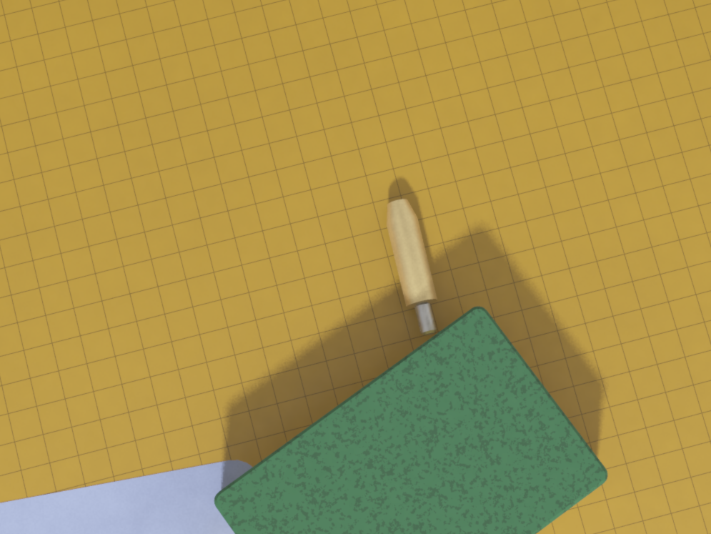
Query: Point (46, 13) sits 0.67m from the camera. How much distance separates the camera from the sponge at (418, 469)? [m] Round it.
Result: 0.61
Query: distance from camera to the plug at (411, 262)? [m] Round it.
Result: 0.64
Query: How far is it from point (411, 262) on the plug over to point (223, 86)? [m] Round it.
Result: 0.1
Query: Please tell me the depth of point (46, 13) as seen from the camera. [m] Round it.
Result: 0.67
